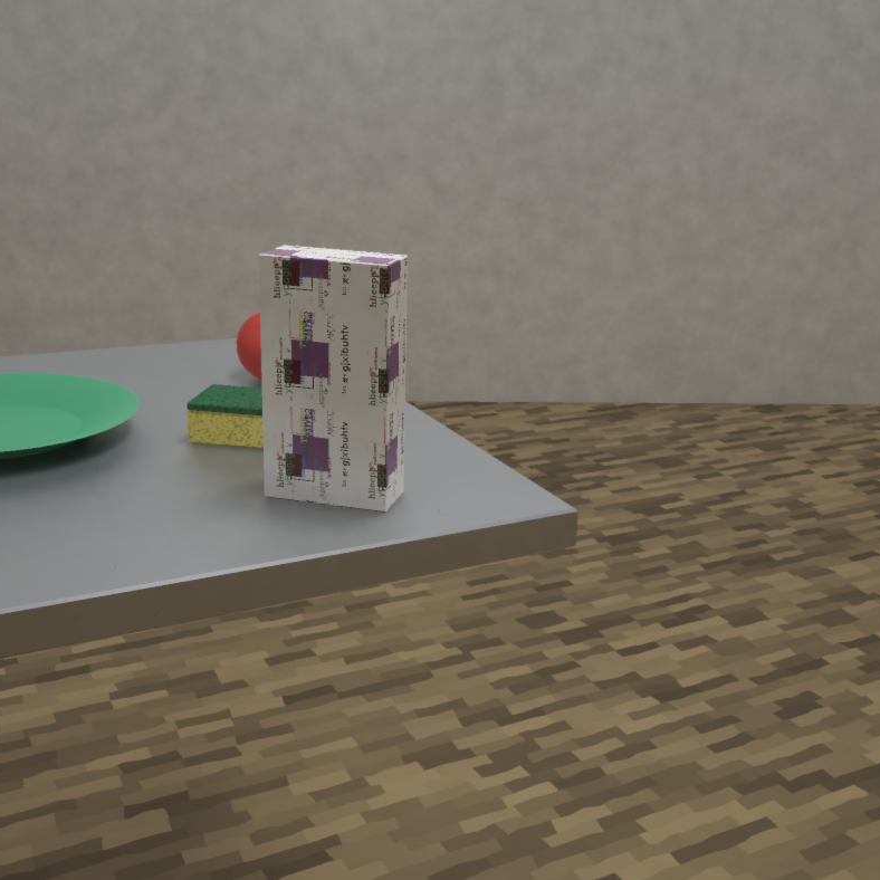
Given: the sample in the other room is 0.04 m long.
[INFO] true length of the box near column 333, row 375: 0.175 m.
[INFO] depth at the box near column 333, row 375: 0.769 m.
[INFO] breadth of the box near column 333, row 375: 0.097 m.
